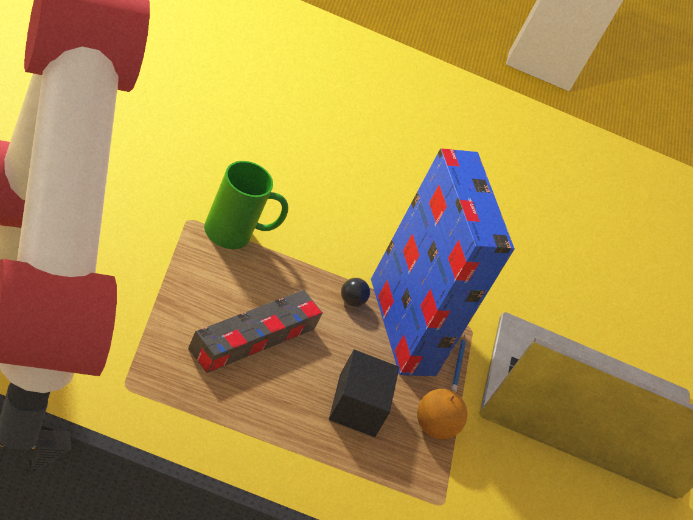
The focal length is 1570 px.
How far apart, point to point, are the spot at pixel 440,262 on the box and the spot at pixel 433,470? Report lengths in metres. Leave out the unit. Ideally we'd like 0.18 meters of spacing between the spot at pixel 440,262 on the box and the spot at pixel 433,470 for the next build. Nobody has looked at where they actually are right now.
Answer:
0.29
